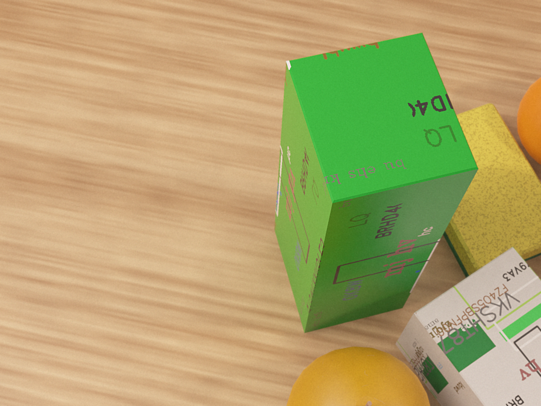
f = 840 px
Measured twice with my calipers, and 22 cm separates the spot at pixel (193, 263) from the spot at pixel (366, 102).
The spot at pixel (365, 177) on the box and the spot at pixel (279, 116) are 25 cm apart.
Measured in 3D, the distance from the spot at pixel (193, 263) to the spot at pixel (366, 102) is 22 cm.
